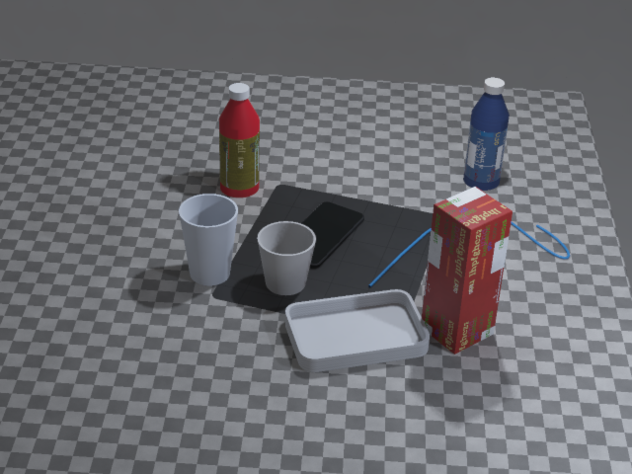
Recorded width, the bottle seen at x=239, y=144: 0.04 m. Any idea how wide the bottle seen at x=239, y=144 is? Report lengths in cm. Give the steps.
True size = 4.0 cm (as stated)
Answer: 4.0 cm
